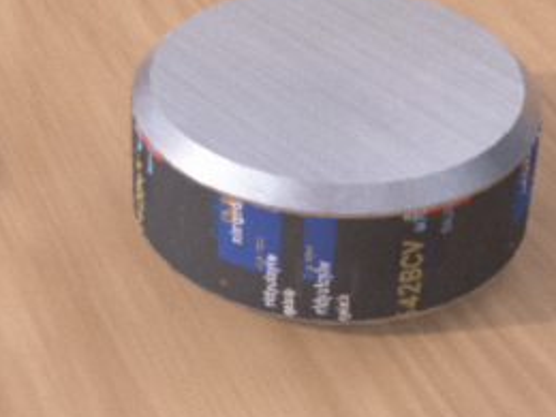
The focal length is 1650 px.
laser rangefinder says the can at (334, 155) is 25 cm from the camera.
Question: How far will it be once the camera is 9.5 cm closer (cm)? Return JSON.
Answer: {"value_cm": 15.5}

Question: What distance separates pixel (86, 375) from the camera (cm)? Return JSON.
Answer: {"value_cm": 25}

